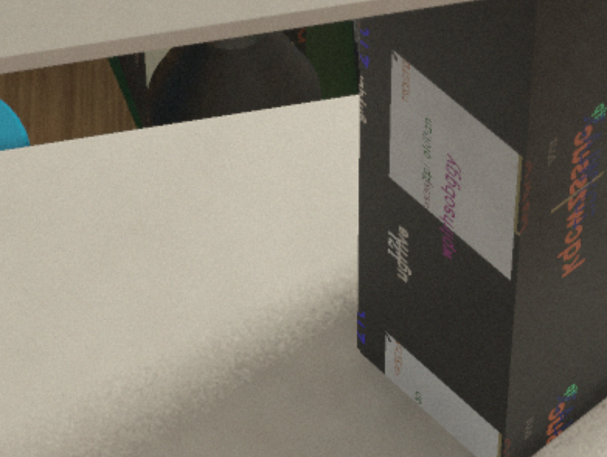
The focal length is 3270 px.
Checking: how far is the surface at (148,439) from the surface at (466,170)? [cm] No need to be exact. 15 cm.
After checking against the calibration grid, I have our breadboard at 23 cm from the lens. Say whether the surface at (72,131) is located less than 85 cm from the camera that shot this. No.
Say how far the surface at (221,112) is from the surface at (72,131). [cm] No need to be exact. 19 cm.
